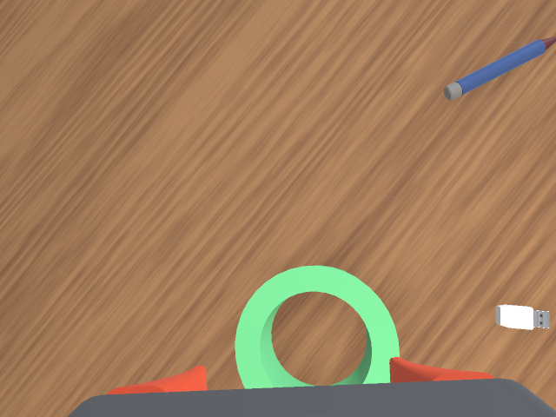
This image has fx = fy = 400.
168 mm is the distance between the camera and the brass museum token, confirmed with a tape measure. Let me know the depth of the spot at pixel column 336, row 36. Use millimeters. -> Approx. 349 mm
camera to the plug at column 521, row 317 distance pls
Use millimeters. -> Approx. 287 mm
